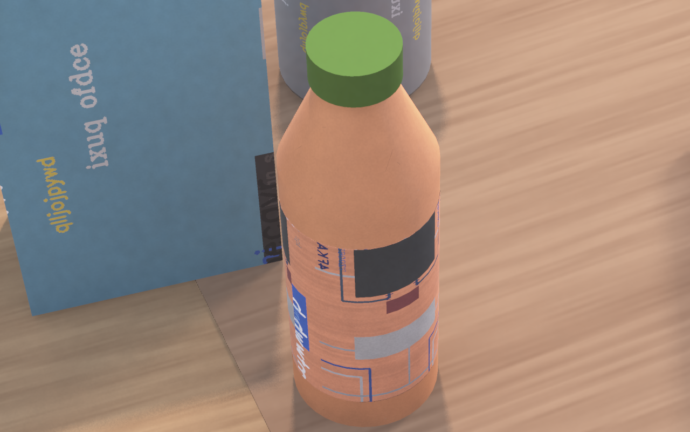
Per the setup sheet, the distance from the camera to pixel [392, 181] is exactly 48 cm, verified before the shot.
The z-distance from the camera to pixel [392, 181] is 48 cm.
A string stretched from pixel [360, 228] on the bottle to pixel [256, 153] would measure 8 cm.
